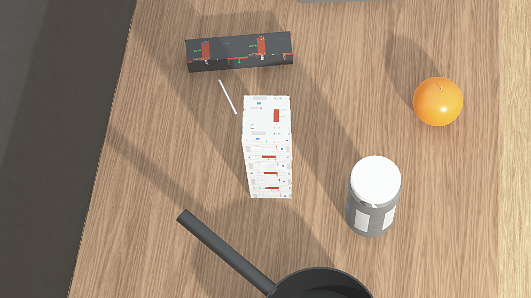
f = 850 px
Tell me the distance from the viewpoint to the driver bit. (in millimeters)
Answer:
1413 mm
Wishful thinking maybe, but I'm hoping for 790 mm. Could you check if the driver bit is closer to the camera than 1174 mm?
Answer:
no
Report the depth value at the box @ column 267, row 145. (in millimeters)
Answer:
1171 mm
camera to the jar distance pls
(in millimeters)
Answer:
1184 mm
